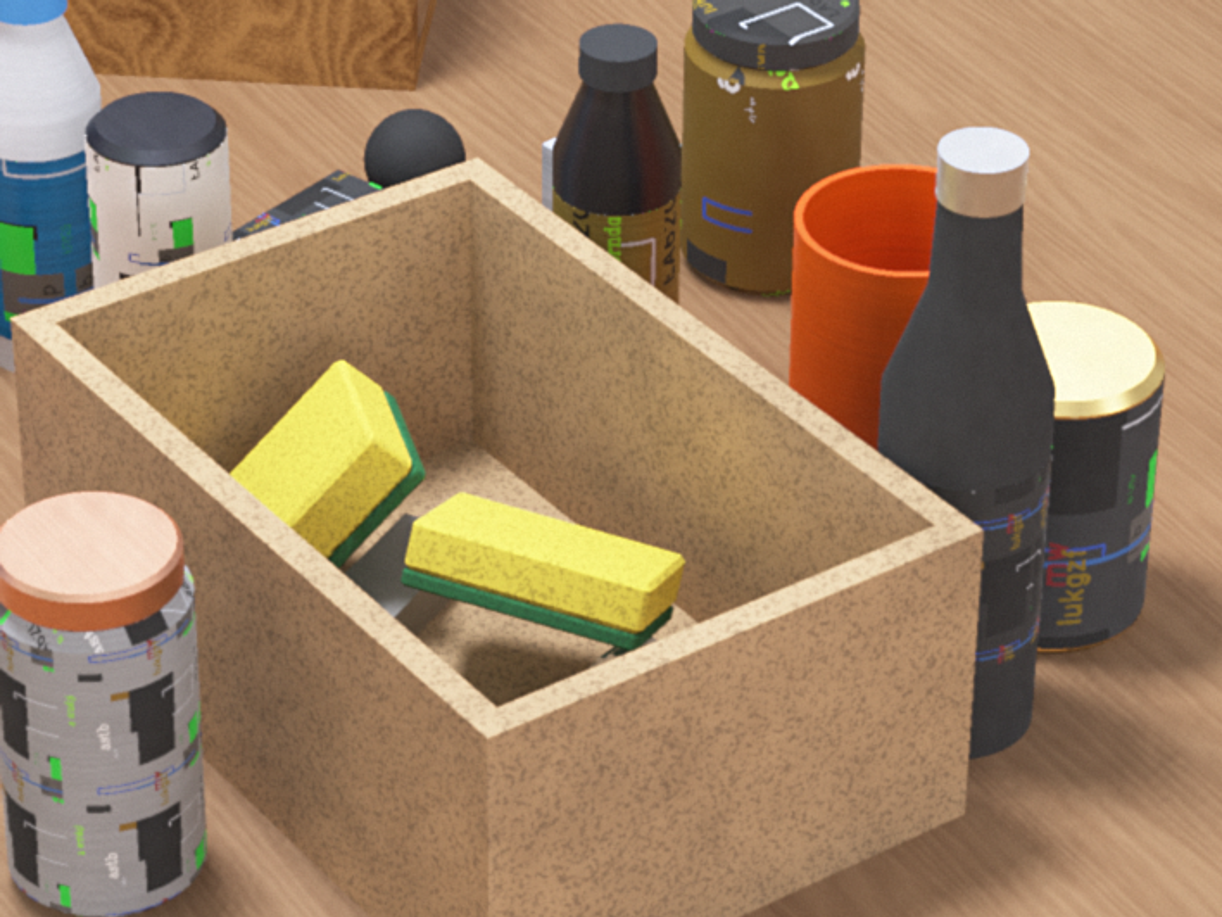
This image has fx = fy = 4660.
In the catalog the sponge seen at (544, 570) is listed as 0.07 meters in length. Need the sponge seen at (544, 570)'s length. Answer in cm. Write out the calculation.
Actual span = 7.0 cm (from the question)
So the length is 7.0 cm.
